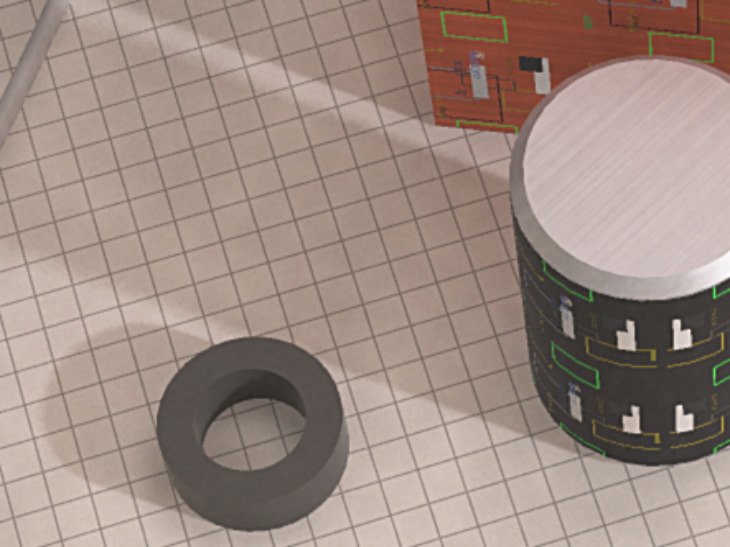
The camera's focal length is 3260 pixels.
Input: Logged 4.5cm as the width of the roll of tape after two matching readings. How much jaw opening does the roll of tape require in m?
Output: 0.045 metres.
